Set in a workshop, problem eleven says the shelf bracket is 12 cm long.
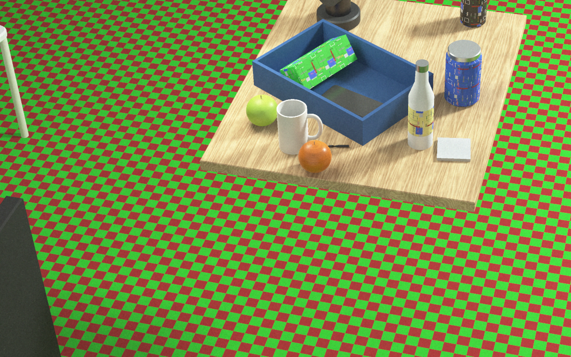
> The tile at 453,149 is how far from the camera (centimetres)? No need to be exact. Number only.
299
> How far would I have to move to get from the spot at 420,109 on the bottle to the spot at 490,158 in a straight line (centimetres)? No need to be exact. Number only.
153
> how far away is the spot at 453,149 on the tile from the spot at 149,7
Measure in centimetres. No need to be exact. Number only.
257
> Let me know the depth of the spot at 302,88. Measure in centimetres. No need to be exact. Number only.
309
